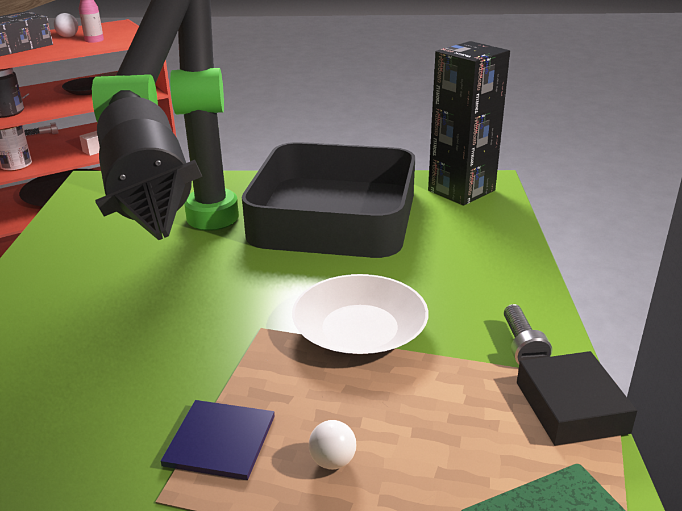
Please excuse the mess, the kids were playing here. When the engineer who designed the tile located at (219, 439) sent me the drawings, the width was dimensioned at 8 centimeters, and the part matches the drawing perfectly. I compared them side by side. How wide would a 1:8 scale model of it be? 1 centimeter
